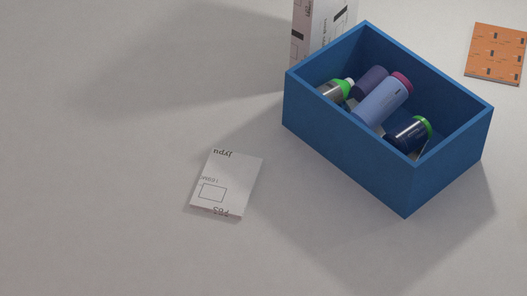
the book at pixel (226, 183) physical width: 0.12 m
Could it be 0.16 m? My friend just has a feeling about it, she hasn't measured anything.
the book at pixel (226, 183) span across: 0.12 m
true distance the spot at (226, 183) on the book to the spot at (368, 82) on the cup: 0.4 m
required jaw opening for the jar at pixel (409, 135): 0.06 m
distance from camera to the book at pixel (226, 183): 2.45 m
